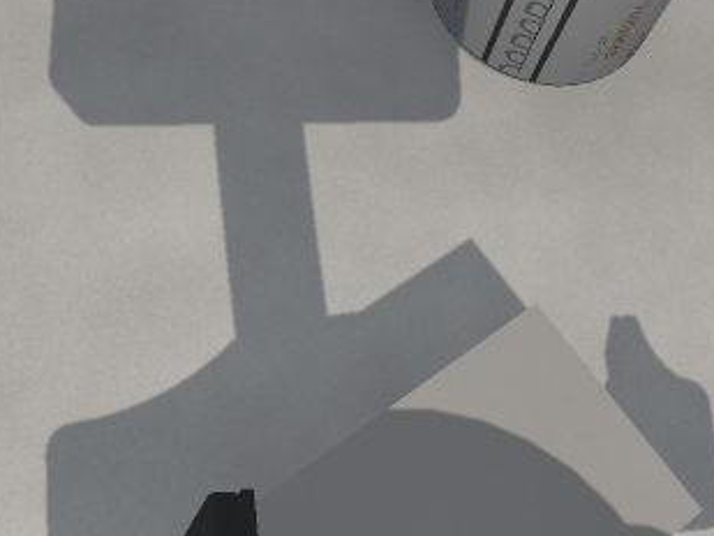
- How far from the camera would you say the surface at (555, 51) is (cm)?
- About 21.9 centimetres.
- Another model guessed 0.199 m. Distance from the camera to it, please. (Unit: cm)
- About 21.9 centimetres.
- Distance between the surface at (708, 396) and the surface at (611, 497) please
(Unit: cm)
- About 7.8 centimetres.
